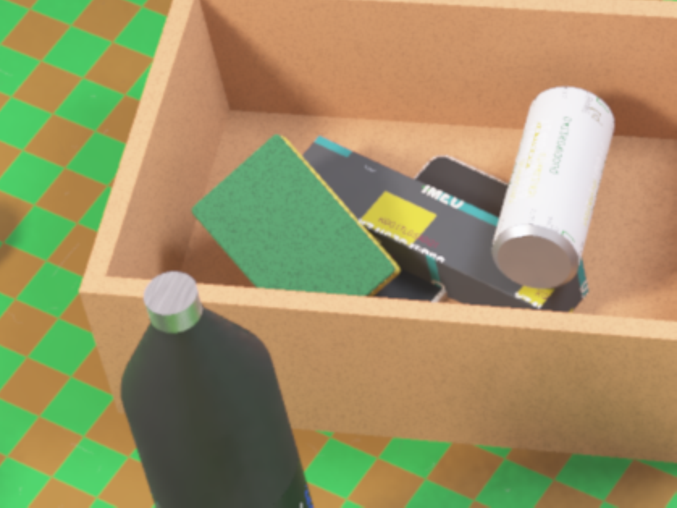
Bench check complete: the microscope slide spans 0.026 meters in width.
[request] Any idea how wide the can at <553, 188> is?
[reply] Approximately 0.05 meters.
